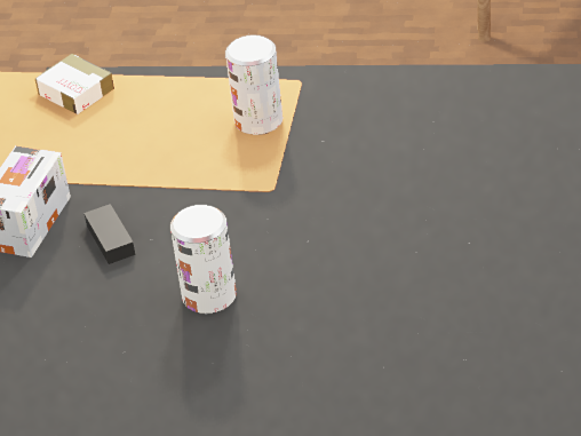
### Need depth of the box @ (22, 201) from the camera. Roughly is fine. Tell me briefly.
I'd say 2.1 meters.

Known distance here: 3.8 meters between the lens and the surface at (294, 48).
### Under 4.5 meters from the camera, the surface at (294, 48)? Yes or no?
yes

